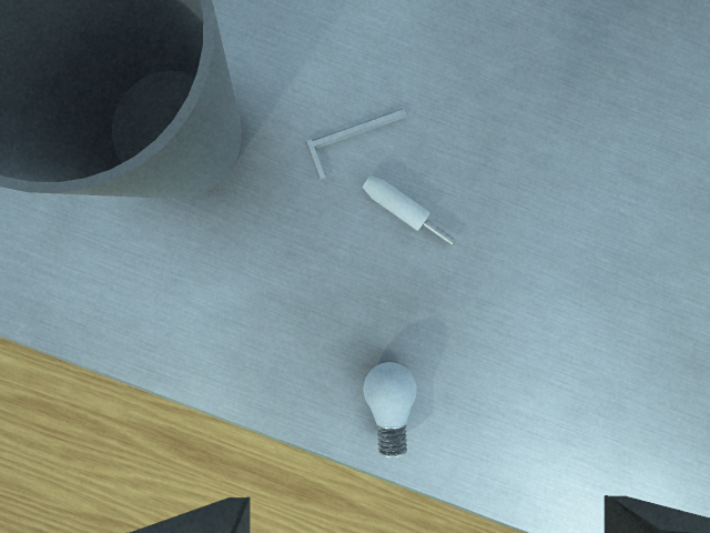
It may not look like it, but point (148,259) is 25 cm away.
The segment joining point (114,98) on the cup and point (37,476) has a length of 101 cm.
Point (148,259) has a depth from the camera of 25 cm.
